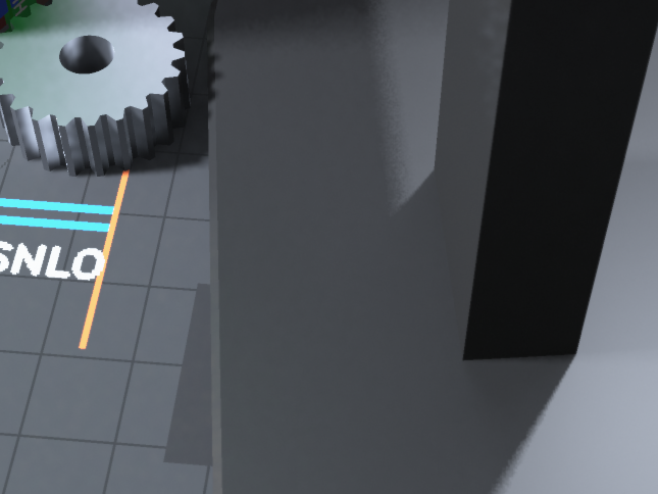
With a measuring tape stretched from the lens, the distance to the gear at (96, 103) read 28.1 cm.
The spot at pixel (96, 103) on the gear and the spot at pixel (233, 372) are 6.7 cm apart.
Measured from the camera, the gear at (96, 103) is 28.1 cm away.
